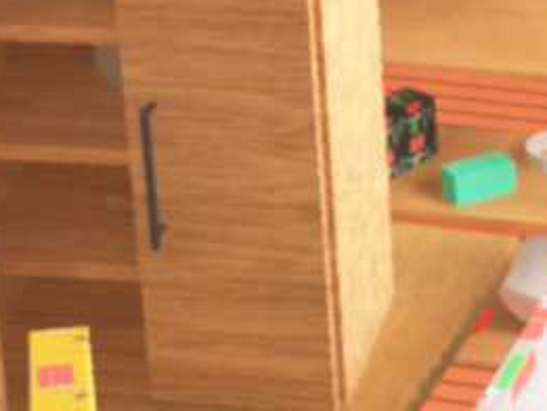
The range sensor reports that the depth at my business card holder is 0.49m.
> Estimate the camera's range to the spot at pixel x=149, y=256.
4.18m or so.
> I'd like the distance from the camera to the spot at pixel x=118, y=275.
Somewhere near 4.22m.
